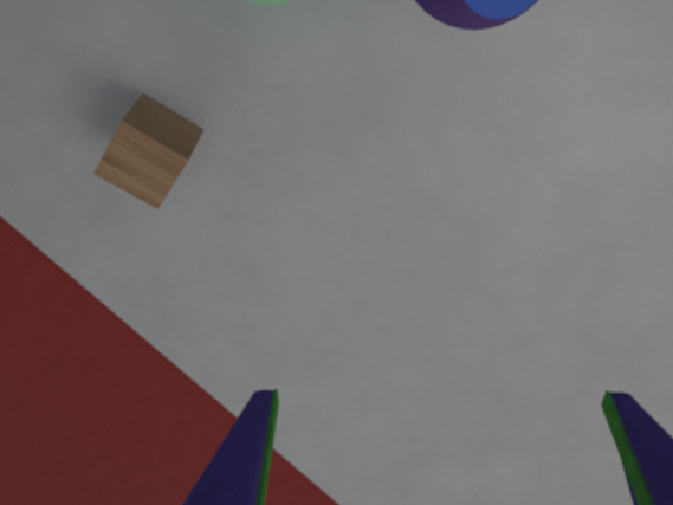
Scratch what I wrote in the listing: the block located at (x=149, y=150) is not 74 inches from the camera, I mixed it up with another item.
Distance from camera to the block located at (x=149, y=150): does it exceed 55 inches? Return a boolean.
false
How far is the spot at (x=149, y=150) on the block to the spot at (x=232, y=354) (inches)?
9 inches
